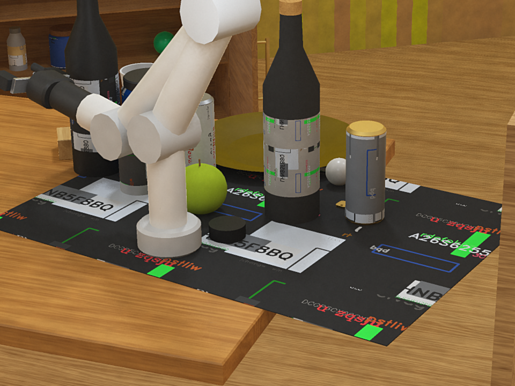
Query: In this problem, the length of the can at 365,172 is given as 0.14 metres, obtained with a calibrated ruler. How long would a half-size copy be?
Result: It works out to 0.07 metres.
